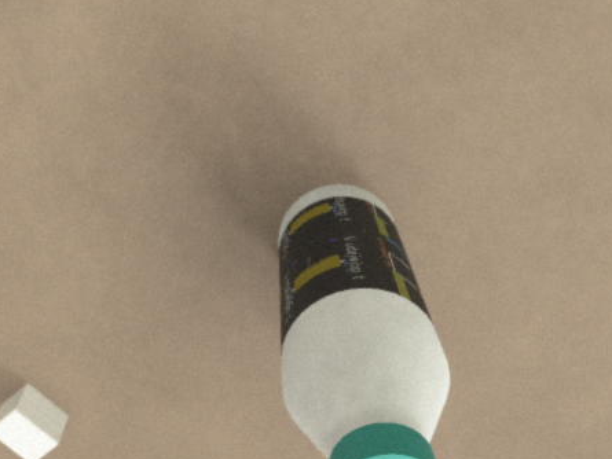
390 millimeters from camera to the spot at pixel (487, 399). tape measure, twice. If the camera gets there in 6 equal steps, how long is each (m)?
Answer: 0.065
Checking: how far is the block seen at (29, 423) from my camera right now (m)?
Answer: 0.356
